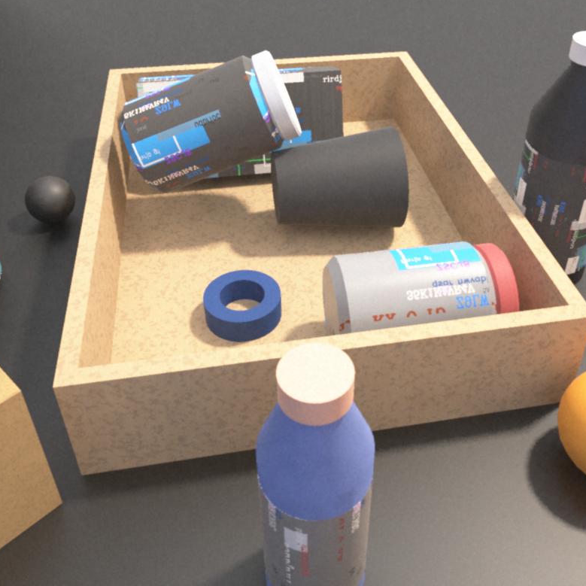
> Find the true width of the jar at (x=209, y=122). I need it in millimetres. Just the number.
75
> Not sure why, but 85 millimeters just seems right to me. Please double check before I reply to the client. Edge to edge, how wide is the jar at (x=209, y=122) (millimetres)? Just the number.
75
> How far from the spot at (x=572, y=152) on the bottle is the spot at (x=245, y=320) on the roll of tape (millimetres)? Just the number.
247
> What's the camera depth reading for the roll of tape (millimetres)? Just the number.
465
